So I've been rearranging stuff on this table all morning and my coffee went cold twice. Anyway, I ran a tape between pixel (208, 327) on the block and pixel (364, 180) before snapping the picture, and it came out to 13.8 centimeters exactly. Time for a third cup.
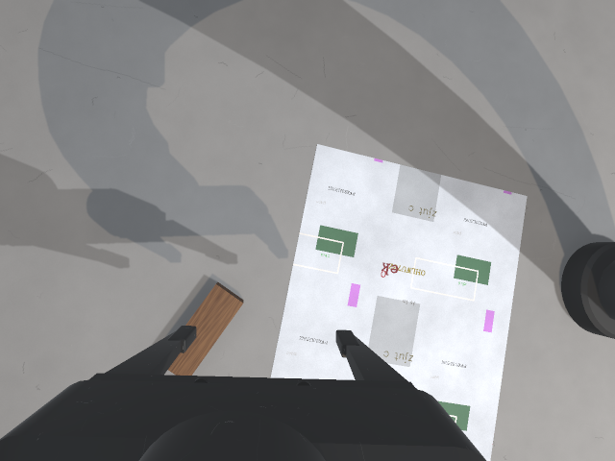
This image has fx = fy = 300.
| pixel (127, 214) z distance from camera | 17.4 centimeters. |
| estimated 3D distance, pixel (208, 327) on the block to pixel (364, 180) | 13.8 centimeters. |
